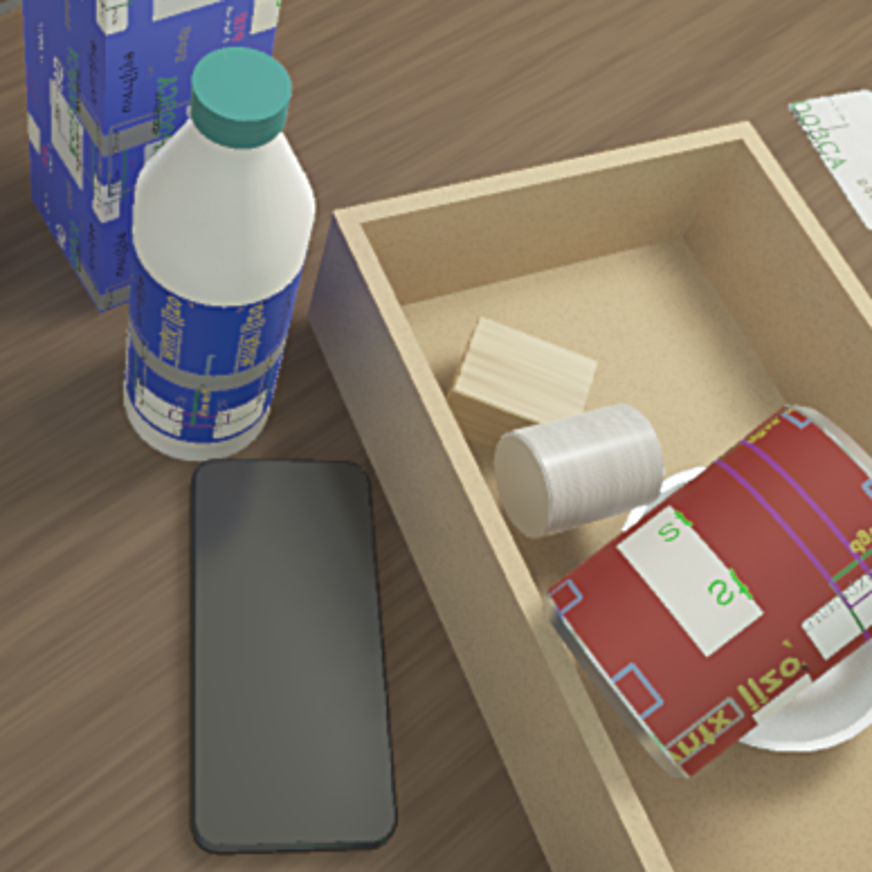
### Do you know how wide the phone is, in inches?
2.8 inches.

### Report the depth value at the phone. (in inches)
19.6 inches.

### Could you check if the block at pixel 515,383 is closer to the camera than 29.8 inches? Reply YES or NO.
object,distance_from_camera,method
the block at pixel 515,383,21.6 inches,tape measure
YES.

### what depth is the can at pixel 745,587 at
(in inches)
16.2 inches.

